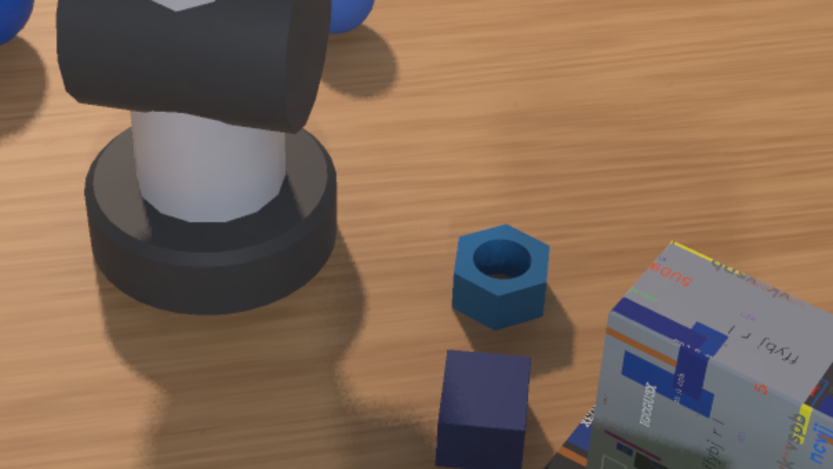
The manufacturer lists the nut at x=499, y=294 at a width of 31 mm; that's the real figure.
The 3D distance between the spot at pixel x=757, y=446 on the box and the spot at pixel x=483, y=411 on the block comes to 152 mm.
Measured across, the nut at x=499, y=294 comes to 31 mm.
